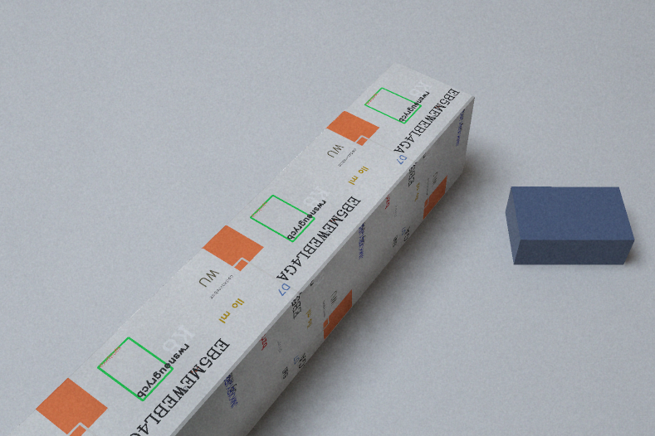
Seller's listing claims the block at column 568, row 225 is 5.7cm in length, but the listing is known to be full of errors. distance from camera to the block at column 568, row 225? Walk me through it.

Real size ≈ 4.5 cm
Edge pixels: (507, 225), (630, 225)
Apparent size = 630 - 507 = 123 px
Focal length ≈ 770 px
Depth = focal length × real size / apparent size = 770 × 4.5 / 123 = 28.2 cm
